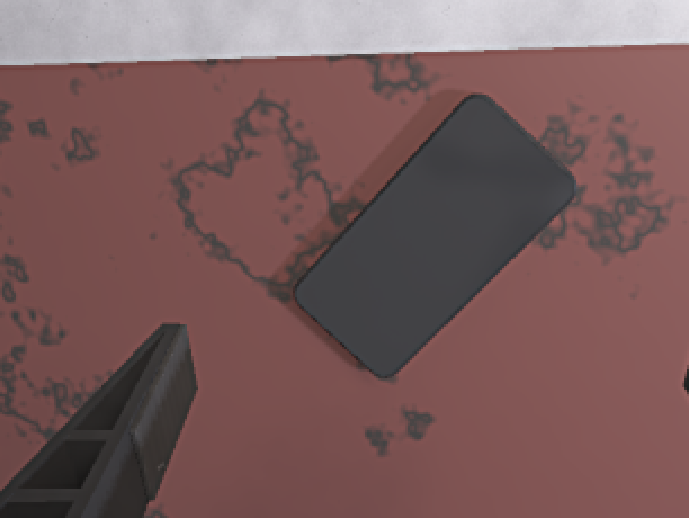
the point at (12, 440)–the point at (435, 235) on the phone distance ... 291mm
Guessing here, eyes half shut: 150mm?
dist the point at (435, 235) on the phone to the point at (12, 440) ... 291mm
